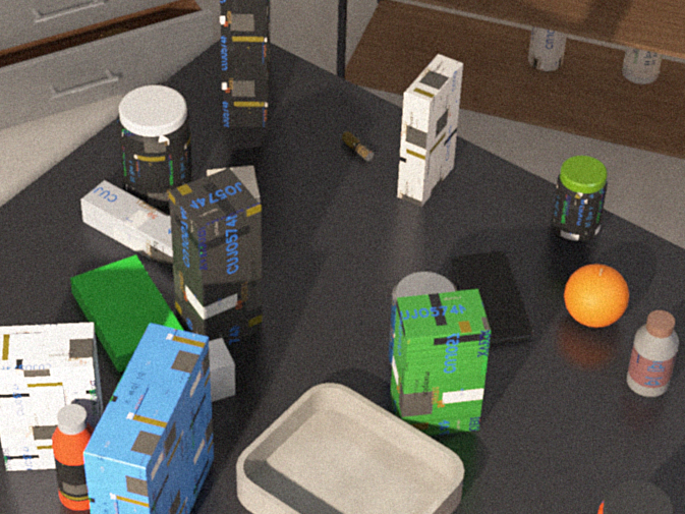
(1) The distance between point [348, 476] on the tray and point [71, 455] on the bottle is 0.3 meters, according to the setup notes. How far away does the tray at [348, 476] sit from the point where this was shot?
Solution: The range from the camera to the tray at [348, 476] is 1.9 meters.
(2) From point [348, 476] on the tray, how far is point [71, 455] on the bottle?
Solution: A straight line from point [348, 476] on the tray to point [71, 455] on the bottle would be 0.3 meters long.
